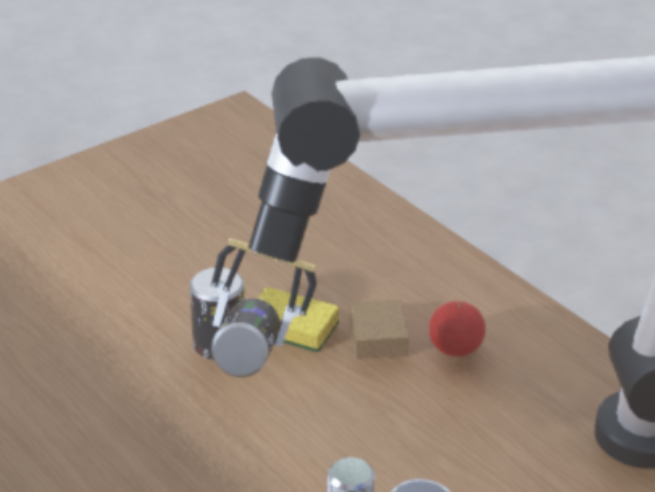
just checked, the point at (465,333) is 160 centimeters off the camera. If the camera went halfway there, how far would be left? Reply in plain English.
That would be 80 centimeters.

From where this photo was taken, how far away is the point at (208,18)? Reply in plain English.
It's 344 centimeters away.

